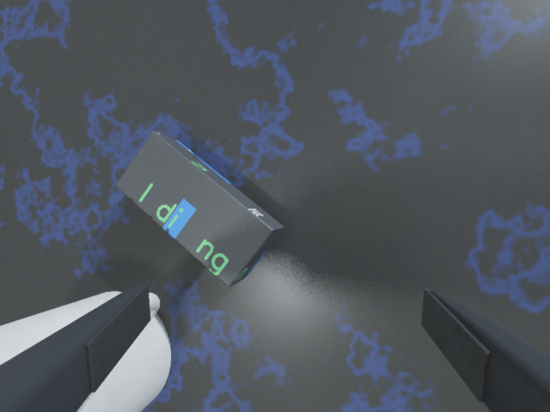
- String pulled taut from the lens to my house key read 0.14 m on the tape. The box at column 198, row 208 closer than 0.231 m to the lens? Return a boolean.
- True
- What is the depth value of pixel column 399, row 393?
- 0.187 m.
